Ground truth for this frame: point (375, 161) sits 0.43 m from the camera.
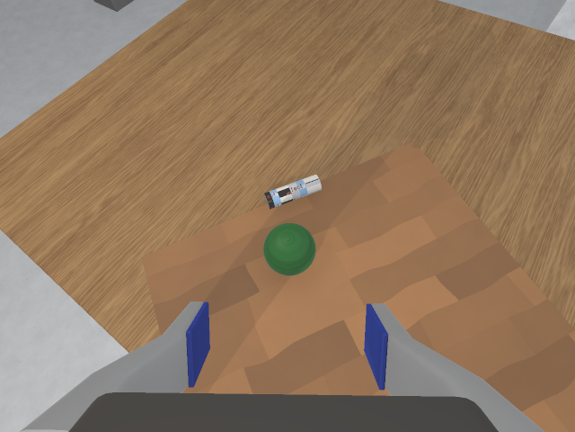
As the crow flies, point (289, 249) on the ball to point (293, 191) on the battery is 0.097 m.
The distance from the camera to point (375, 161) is 0.43 m.
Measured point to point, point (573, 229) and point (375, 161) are 0.237 m apart.
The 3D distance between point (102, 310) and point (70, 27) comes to 2.004 m.
